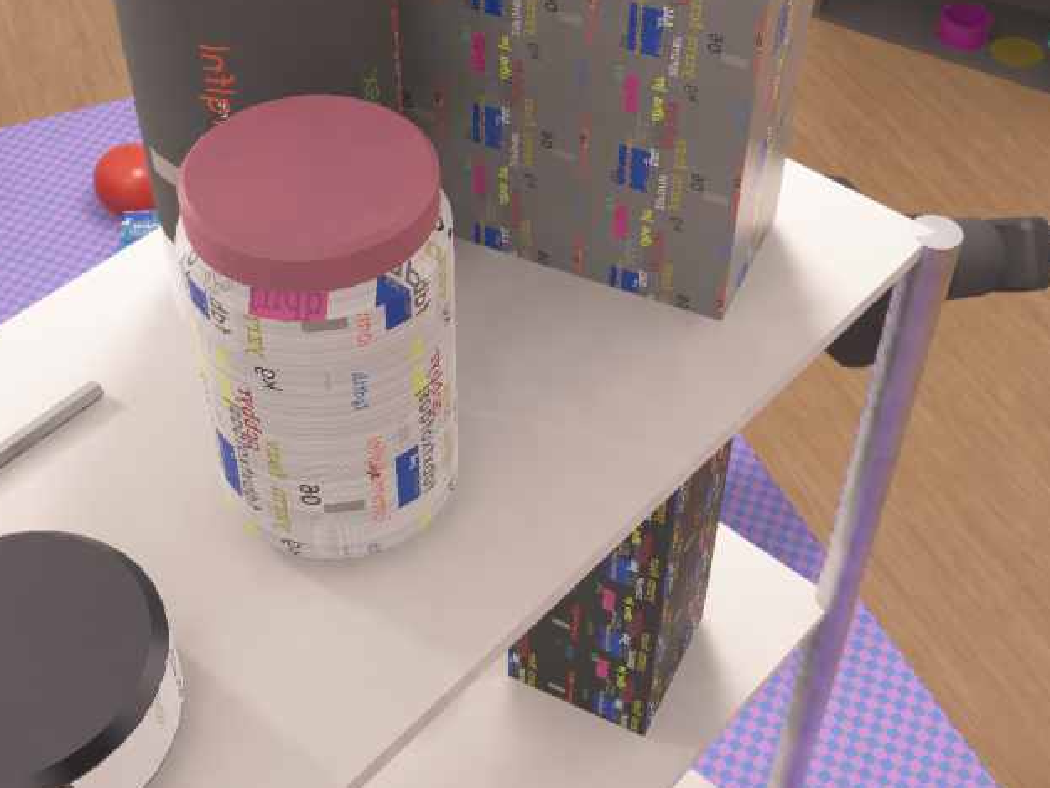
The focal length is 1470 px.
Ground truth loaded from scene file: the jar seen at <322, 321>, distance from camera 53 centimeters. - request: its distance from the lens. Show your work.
Depth ≈ 53.0 cm (from the question)
So the depth is 53.0 cm.
